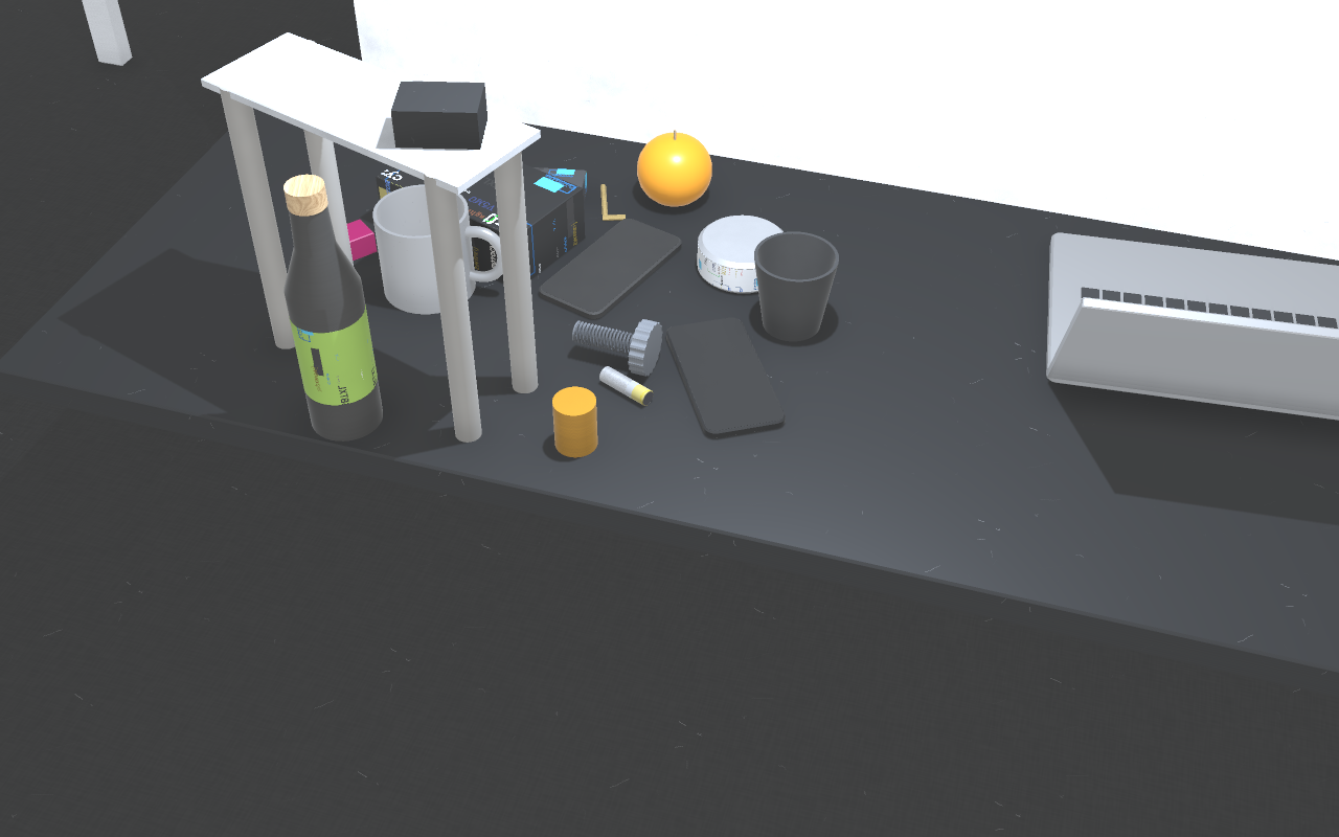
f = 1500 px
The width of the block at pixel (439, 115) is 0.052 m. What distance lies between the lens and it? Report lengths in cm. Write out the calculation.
Real size = 5.2 cm (from the question)
Endpoints: (391, 114), (486, 116)
Size in the image = sqrt((486 - 391)**2 + (116 - 114)**2) = 95 px
Depth = focal length * real size / size in the image = 1500 * 5.2 / 95 = 82.1 cm
